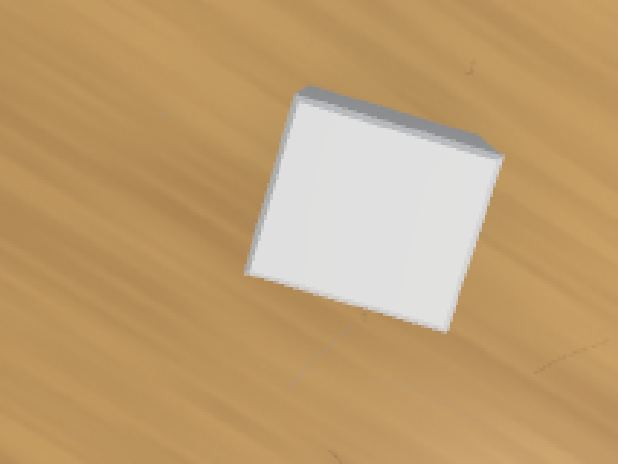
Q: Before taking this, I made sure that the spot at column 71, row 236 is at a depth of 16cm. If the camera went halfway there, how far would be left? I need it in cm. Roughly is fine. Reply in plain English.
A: It works out to 8cm.
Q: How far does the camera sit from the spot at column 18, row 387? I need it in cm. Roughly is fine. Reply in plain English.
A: The scene depth at the spot at column 18, row 387 is 17cm.
